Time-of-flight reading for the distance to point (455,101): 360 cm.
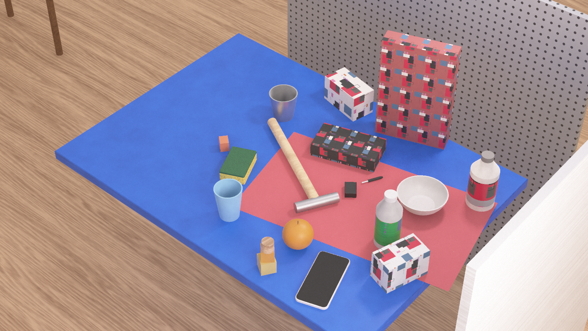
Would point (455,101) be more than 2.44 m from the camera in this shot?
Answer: yes
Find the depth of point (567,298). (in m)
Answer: 2.94
